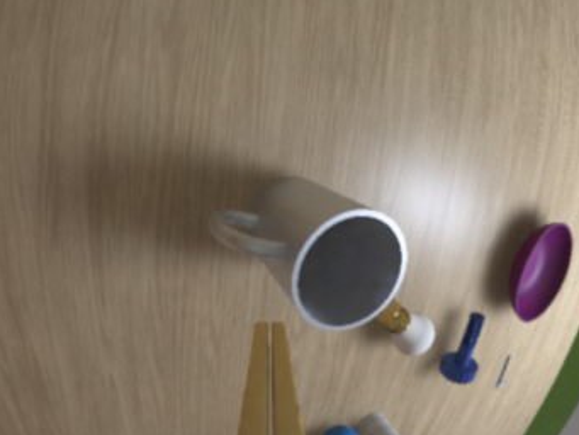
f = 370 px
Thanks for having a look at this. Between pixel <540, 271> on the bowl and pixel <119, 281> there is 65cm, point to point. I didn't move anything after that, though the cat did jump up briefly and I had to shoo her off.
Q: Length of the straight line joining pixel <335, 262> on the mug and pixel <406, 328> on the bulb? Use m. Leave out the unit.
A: 0.145
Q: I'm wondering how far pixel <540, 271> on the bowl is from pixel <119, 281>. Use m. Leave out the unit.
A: 0.65
